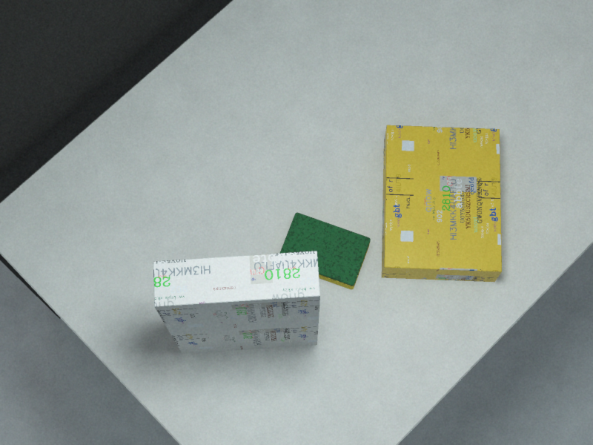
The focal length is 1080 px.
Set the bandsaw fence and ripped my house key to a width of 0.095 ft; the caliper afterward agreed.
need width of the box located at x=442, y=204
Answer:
0.5 ft.
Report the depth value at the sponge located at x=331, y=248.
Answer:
5 ft.
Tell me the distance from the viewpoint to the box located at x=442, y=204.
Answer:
5 ft.
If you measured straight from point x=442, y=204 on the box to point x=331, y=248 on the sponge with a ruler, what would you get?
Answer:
0.6 ft.
